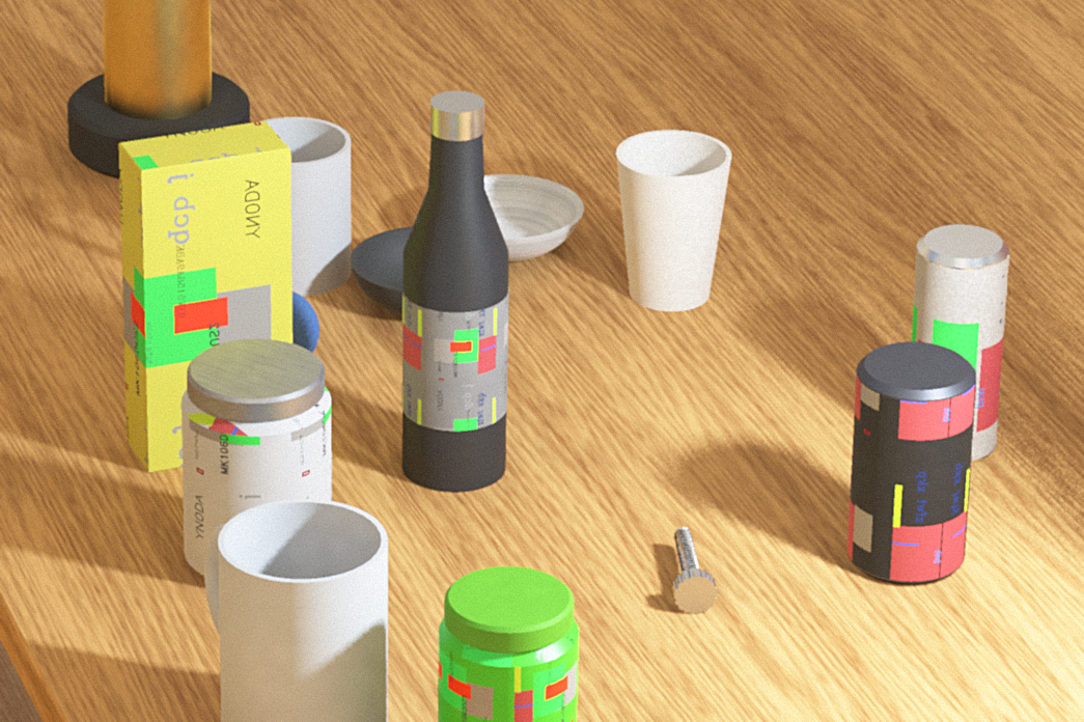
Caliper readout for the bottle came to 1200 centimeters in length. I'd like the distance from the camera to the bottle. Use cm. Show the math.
1200 centimeters can't be right, so I'll go by the picture.
Physical size ≈ 23.7 cm
Edge pixels: (455, 91), (455, 492)
Size in the image = 492 − 91 = 401 px
Focal length ≈ 4580 px
Depth = focal length × physical size / size in the image = 4580 × 23.7 / 401 = 270.7 cm
